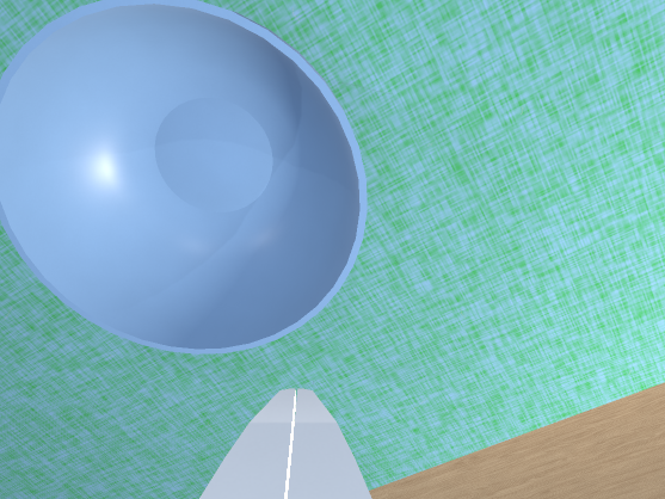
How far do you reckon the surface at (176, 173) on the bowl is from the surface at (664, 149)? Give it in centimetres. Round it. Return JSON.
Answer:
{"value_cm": 25}
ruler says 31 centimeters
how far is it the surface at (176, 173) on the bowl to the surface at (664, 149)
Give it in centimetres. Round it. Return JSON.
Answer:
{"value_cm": 31}
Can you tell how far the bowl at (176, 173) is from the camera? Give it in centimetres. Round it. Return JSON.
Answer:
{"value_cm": 34}
